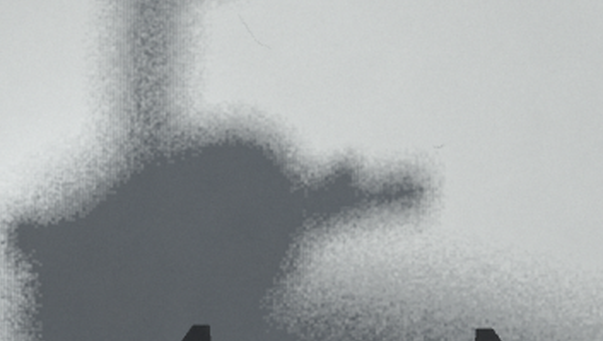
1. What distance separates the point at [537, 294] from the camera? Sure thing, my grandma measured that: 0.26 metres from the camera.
0.26 metres
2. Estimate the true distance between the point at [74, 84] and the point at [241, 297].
0.09 metres
